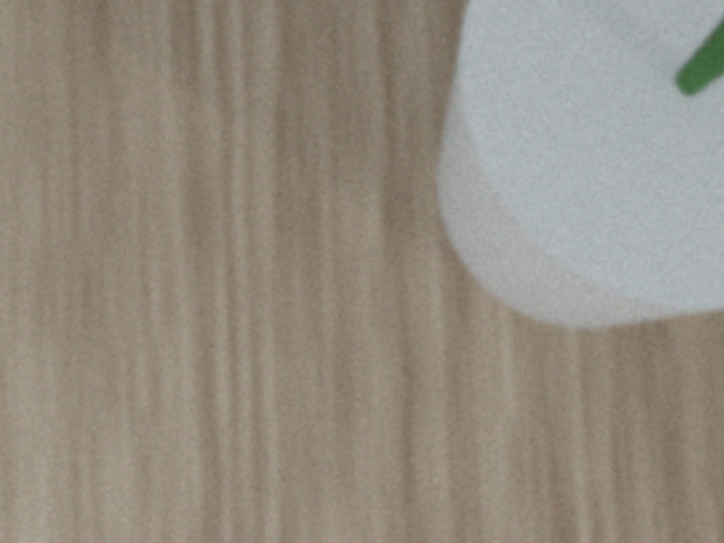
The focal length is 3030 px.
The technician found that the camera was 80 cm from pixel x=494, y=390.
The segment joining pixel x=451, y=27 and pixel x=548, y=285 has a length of 11 cm.
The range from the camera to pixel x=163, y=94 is 80 cm.
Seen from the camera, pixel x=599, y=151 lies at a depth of 71 cm.
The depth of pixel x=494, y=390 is 80 cm.
